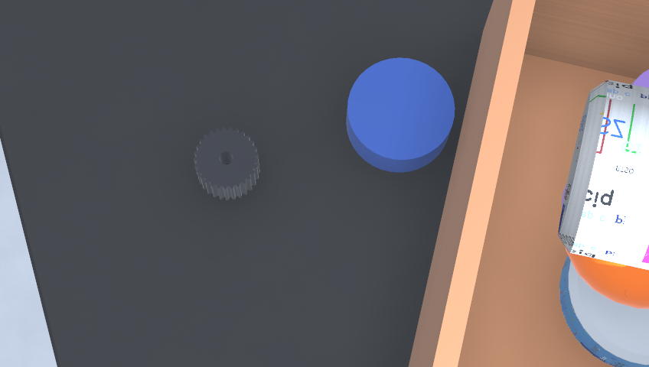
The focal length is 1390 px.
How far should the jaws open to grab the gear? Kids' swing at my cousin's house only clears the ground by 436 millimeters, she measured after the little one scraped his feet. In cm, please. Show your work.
Depth ≈ 75.2 cm
Edges: (195, 166), (258, 159)
Size in the image = √((258 - 195)² + (166 - 159)²) = 63 px
Actual size = depth · size in the image / focal length = 75.2 · 63 / 1390 = 3.4 cm
